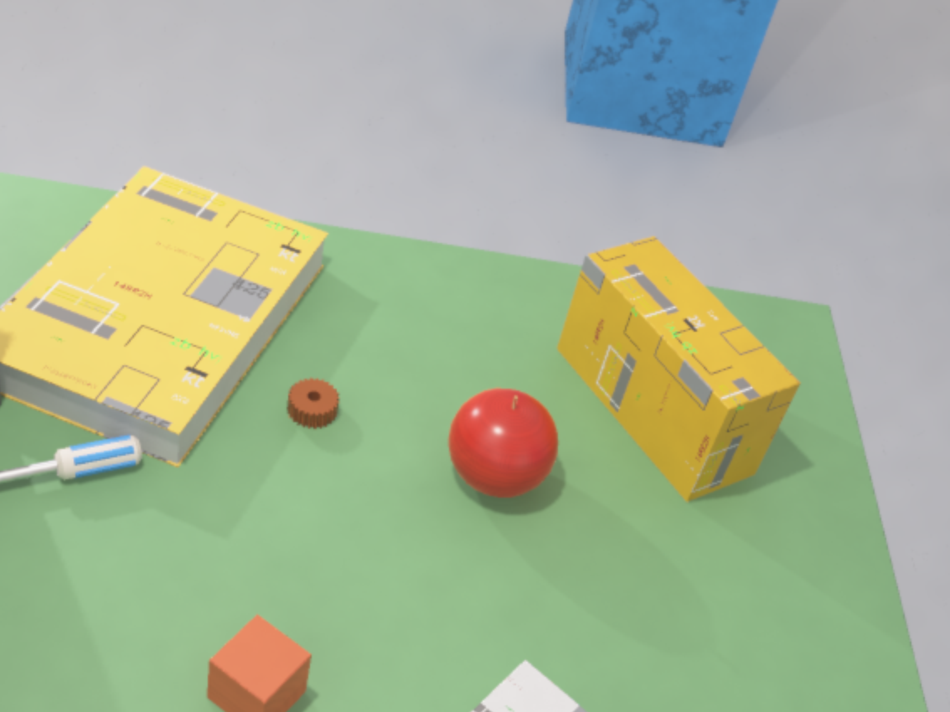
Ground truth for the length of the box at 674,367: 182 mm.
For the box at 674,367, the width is 111 mm.
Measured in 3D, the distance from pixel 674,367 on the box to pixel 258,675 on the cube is 348 mm.
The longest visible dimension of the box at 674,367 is 182 mm.
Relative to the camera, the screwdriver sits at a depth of 817 mm.
